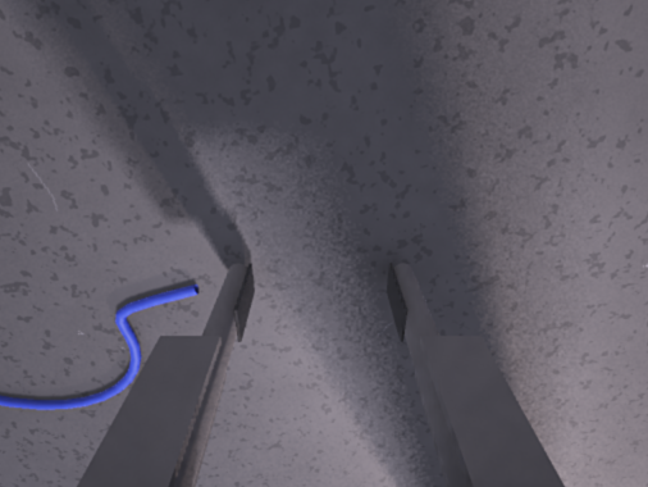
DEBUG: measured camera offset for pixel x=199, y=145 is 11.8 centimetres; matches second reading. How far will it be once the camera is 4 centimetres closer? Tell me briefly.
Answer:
It works out to 7.8 centimetres.
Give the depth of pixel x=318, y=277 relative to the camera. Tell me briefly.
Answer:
The depth is 14.1 centimetres.
